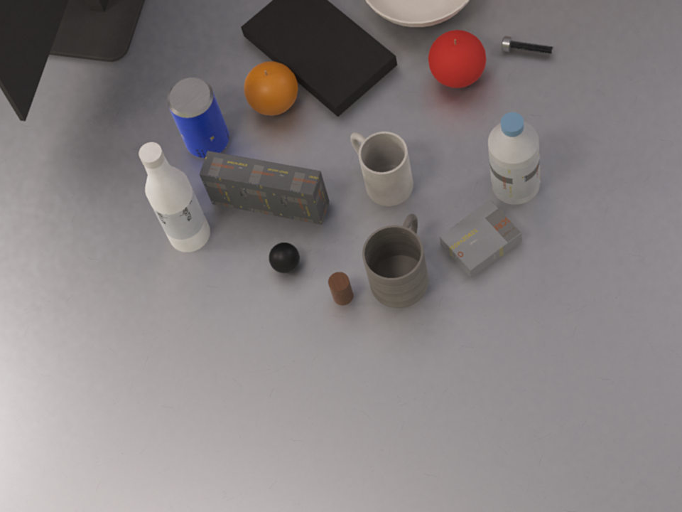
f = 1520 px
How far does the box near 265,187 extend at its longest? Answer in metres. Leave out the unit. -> 0.18
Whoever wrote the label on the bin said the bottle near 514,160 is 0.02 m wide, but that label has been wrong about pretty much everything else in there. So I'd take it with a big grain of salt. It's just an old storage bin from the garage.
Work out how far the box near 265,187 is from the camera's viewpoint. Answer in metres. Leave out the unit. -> 2.08
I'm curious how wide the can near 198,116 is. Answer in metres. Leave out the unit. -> 0.06
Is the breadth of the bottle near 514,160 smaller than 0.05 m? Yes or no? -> no
